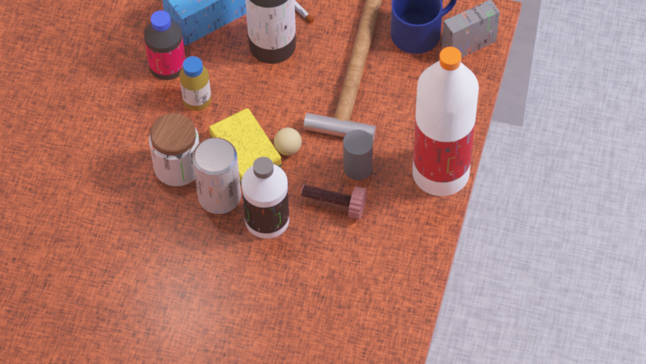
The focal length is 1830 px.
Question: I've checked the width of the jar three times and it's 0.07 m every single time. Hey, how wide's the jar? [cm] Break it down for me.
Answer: True size: about 7.0 cm (from the question)
No estimate is needed, so the answer is 7.0 cm.
